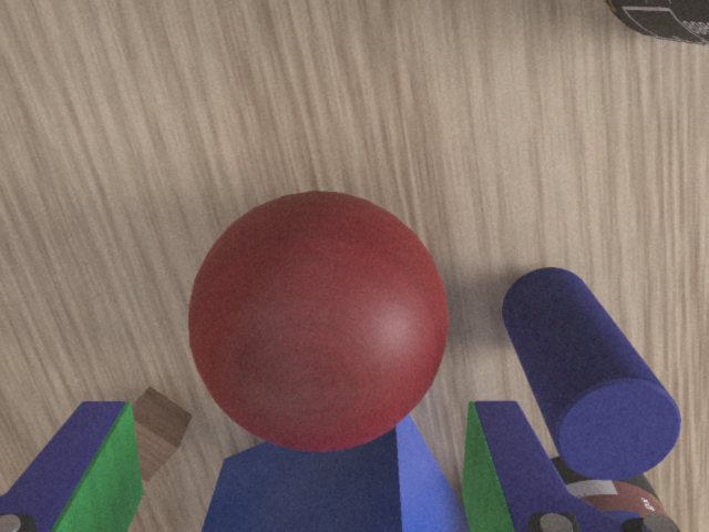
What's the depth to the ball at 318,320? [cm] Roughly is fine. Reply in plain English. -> The depth is 14 cm.
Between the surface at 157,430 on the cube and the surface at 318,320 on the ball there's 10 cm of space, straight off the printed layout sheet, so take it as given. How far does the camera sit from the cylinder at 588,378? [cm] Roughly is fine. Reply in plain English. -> 15 cm.
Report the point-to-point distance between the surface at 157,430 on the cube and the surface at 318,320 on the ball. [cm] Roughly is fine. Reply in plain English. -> That's given as 10 cm.
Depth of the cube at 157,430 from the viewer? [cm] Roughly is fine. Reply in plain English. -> Depth: 21 cm.
